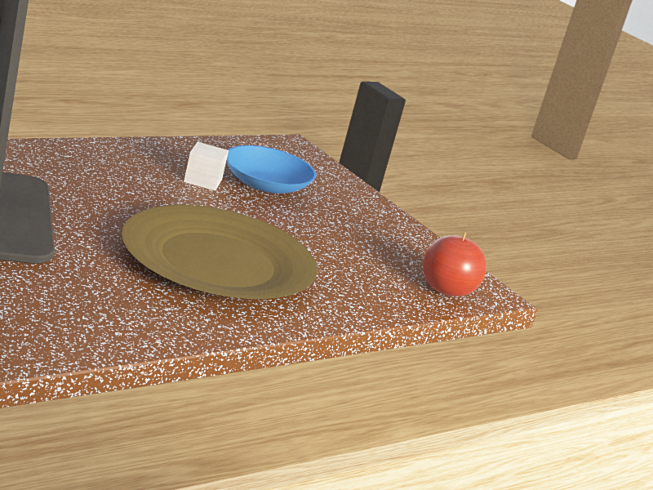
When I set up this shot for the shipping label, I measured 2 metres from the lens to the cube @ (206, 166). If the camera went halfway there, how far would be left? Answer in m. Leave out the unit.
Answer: 1
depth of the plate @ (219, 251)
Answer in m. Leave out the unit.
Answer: 1.81
